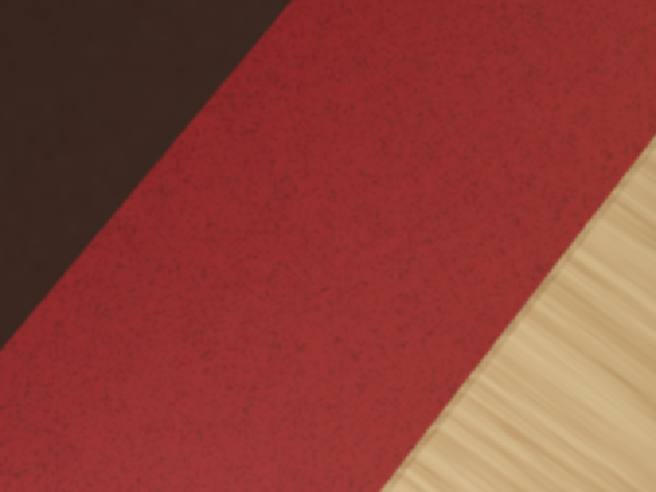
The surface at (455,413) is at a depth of 52 cm.
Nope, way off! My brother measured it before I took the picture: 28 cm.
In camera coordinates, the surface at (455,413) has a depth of 28 cm.
